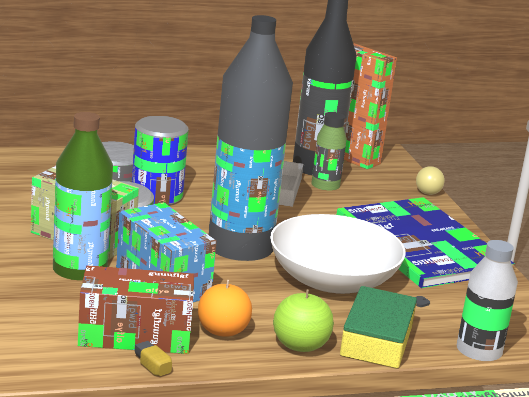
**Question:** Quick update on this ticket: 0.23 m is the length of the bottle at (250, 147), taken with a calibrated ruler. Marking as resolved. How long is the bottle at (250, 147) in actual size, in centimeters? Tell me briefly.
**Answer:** The longest visible dimension of the bottle at (250, 147) is 23 cm.

